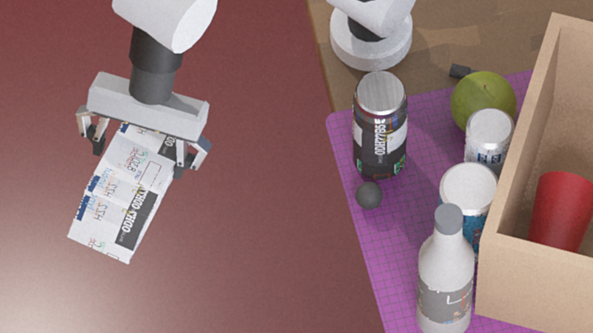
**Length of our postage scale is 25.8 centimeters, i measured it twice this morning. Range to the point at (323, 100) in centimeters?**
462 cm

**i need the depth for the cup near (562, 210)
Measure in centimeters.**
365 cm

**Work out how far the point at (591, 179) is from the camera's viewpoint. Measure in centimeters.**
375 cm

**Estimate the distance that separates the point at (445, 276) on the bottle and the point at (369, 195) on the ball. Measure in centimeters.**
22 cm

